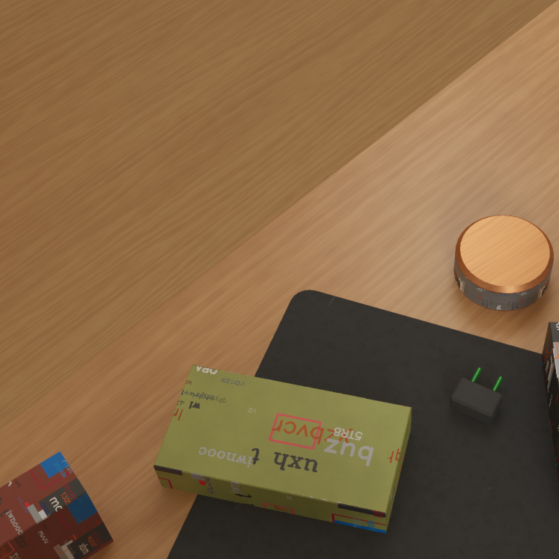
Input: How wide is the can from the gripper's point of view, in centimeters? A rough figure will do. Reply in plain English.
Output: 8 cm
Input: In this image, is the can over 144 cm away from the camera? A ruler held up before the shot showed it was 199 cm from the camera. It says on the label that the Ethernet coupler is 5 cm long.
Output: yep
